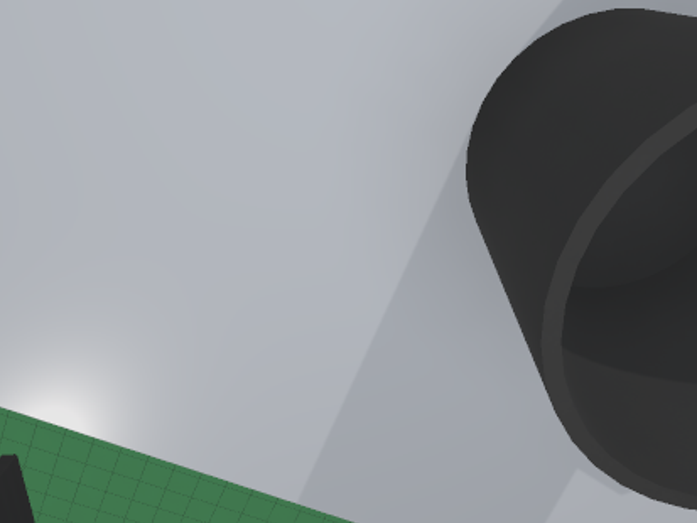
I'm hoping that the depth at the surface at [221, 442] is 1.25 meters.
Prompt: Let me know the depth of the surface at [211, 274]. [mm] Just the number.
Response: 194

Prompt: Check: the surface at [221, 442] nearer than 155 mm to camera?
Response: No

